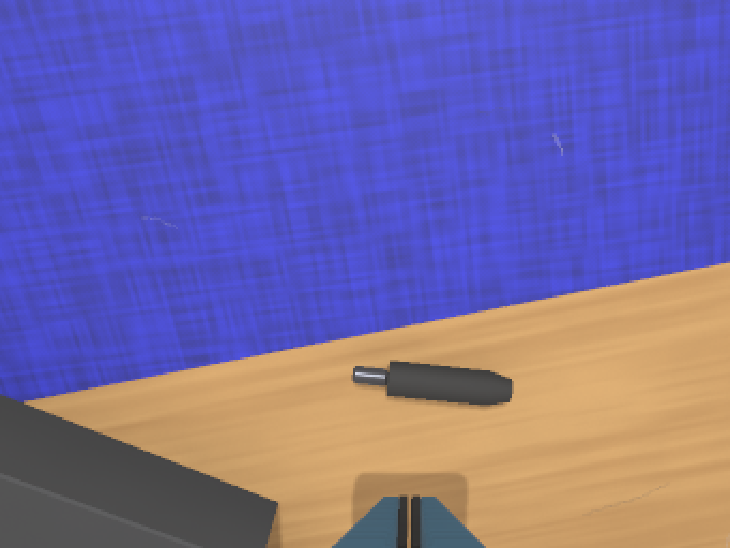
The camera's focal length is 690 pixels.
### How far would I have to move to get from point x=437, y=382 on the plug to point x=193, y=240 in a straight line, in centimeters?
Looks like 8.4 centimetres.

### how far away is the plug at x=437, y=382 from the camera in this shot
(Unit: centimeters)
It's roughly 20.7 centimetres from the lens.

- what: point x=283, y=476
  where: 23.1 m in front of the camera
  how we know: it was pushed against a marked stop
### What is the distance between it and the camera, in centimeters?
Roughly 23.1 centimetres. The 23.1 m figure must have the wrong number or unit.

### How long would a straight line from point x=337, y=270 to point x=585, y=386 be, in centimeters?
They're about 8.9 centimetres apart.

